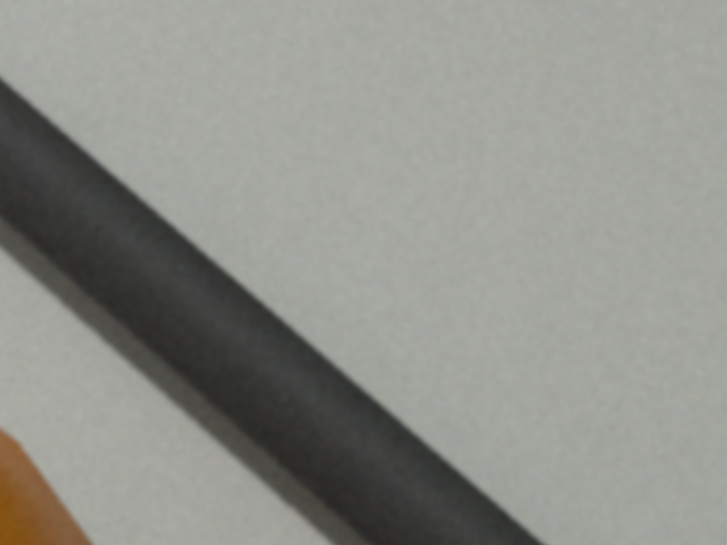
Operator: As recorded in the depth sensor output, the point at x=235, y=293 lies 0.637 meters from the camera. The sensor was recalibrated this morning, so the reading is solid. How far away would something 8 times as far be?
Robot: That comes to 5.096 meters.
